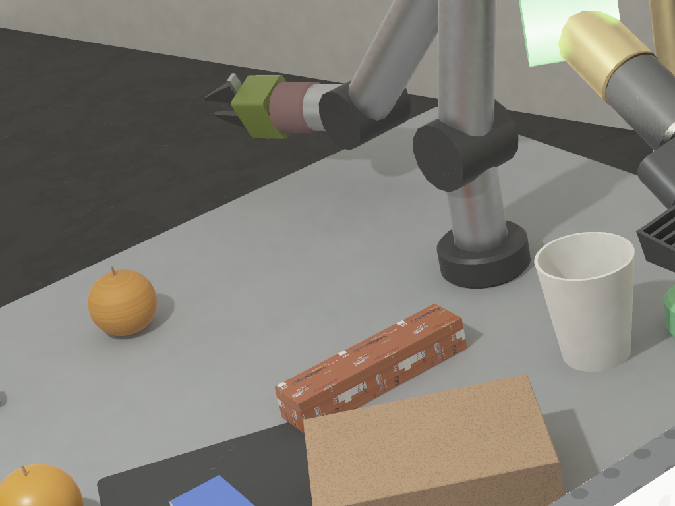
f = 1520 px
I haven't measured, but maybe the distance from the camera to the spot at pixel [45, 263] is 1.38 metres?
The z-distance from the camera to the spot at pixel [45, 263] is 3.76 metres.
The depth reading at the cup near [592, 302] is 1.35 metres.
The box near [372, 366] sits 1.41 metres from the camera.
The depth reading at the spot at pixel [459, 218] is 1.56 metres.
